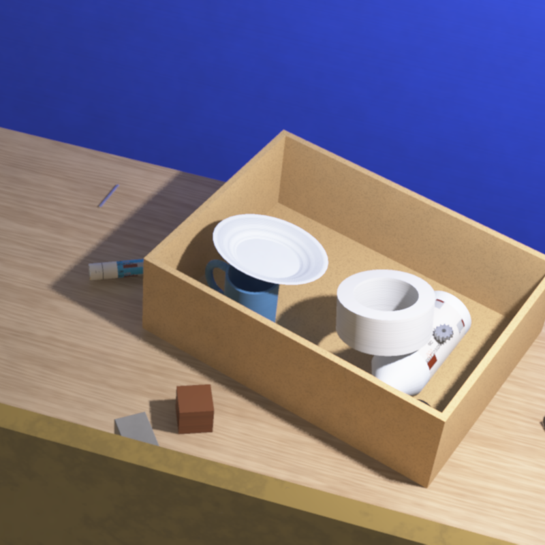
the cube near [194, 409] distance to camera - 1.55 meters
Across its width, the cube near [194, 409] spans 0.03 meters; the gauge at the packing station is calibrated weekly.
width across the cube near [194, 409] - 0.03 meters
